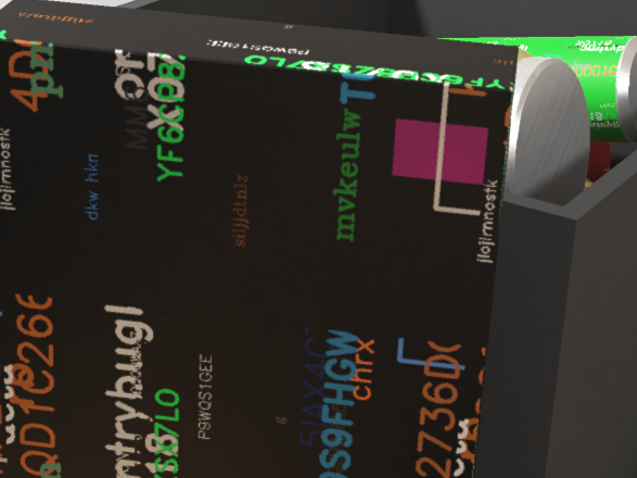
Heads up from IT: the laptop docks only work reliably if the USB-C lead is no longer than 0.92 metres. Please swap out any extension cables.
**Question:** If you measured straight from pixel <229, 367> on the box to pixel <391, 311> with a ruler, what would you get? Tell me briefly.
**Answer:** My estimate is 0.063 metres.

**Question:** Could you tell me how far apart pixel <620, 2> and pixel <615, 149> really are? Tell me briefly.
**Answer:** Straight line: 0.093 metres.

